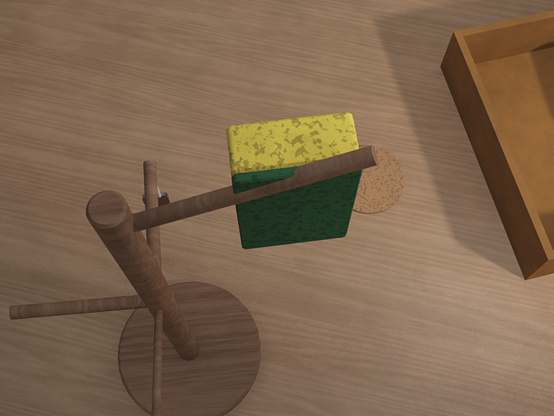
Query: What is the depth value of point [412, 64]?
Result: 0.924 meters
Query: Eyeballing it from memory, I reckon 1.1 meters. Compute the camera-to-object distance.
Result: 0.924 meters
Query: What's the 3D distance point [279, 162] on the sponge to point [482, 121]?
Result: 0.518 meters
